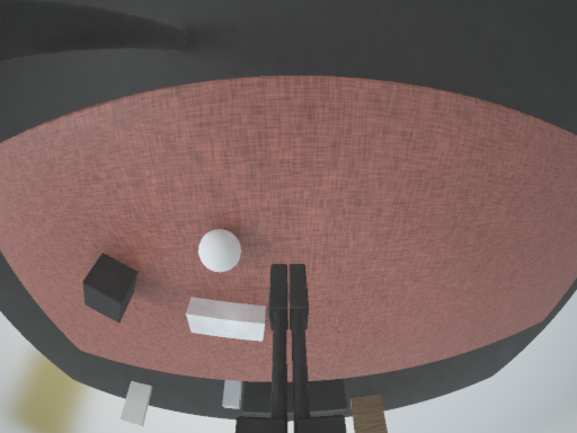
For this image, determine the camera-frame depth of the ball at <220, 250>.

22.5 centimetres

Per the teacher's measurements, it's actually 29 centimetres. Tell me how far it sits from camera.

29 centimetres

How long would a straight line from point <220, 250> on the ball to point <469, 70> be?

140.3 centimetres

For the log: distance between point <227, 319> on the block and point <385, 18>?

123.2 centimetres

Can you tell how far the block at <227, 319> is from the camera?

38.7 centimetres

